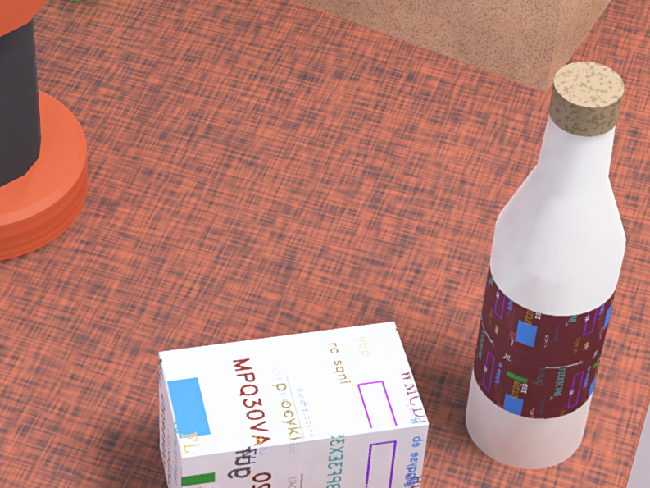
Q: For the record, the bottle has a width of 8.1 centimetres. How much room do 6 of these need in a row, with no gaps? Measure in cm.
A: It works out to 48.6 centimetres.
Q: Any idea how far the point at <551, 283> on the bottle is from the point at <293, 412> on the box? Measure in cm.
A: 18.4 centimetres
